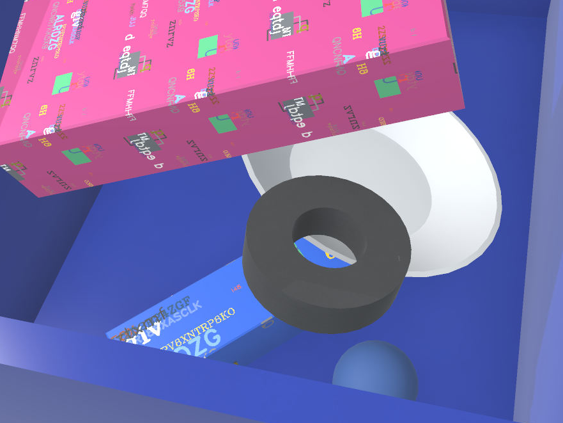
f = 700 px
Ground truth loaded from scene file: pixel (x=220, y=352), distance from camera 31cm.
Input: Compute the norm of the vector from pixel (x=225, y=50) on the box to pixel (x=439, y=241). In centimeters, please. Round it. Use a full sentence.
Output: A string stretched from pixel (x=225, y=50) on the box to pixel (x=439, y=241) would measure 14cm.
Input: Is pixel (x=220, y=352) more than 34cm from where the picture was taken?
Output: nope
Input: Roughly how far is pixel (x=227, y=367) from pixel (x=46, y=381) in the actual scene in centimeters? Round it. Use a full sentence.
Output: The Euclidean distance from pixel (x=227, y=367) to pixel (x=46, y=381) measures 4cm.
